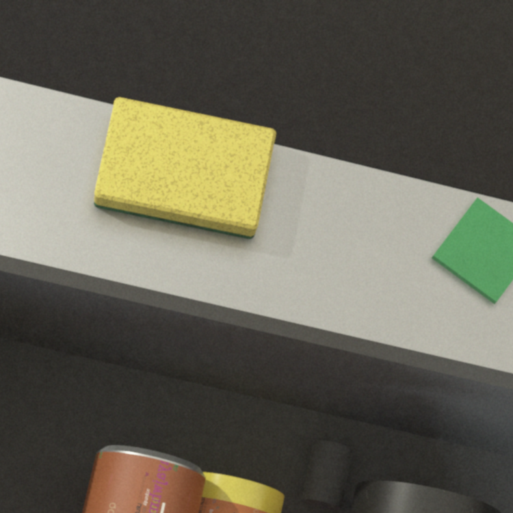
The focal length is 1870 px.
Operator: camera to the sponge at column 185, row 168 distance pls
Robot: Around 120 cm.
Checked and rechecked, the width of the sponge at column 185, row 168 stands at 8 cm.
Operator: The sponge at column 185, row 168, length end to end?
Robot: 12 cm end to end.
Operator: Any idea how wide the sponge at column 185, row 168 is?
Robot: You said it's 8 cm.
